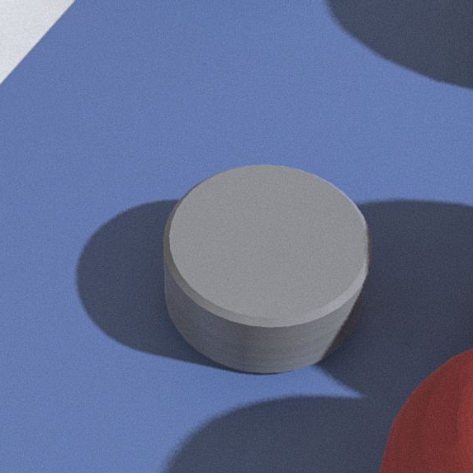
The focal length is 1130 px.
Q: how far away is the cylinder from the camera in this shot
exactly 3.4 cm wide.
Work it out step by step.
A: True span ≈ 3.4 cm (given)
Edges: (164, 268), (369, 268)
Span in the image = 369 - 164 = 205 px
Depth = focal length * true span / span in the image = 1130 * 3.4 / 205 = 18.7 cm
